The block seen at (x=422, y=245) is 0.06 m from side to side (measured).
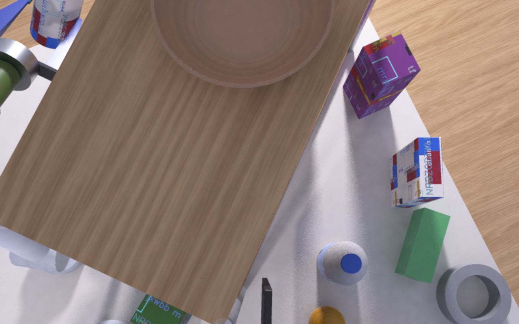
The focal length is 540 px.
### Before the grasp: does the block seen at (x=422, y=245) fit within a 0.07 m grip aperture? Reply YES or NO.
YES.

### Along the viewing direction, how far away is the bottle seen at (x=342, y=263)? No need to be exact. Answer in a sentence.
Along the camera's viewing axis, the bottle seen at (x=342, y=263) is 0.71 m out.

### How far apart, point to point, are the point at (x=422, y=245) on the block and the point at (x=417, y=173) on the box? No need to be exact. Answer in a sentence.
The distance from the point at (x=422, y=245) on the block to the point at (x=417, y=173) on the box is 0.13 m.

